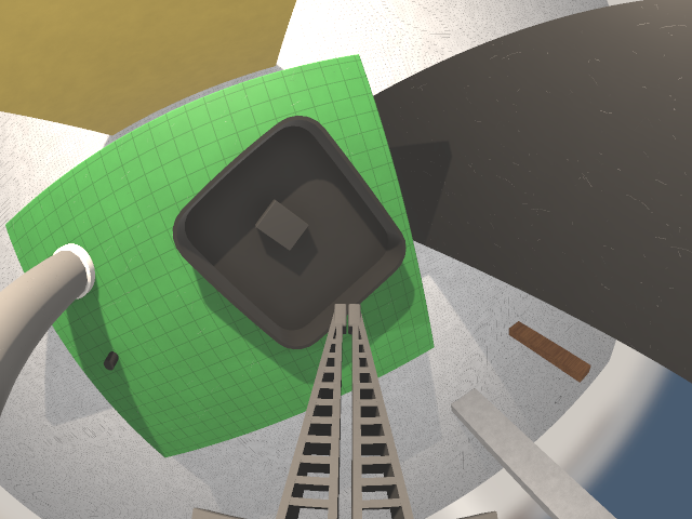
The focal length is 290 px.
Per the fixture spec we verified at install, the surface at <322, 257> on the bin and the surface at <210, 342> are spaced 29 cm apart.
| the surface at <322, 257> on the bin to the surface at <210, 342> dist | 29 cm. |
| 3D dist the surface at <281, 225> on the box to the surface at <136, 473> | 264 cm. |
